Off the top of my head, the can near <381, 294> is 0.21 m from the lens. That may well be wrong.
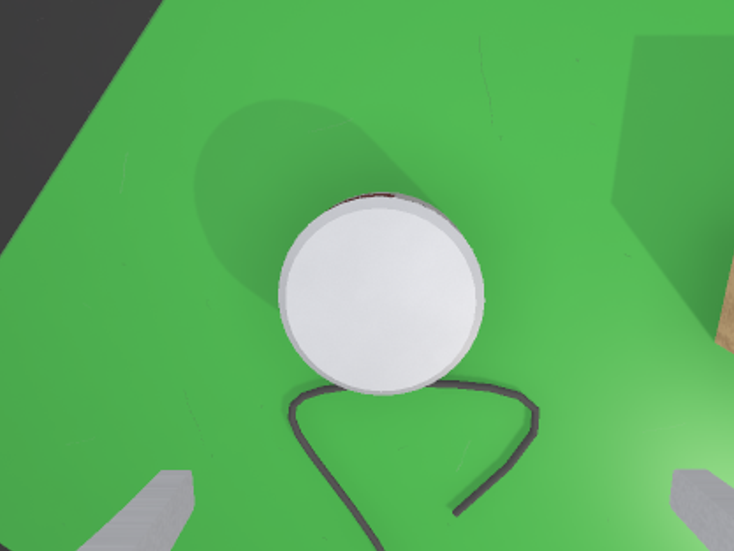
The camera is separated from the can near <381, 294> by 0.2 m.
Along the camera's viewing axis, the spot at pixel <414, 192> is 0.22 m out.
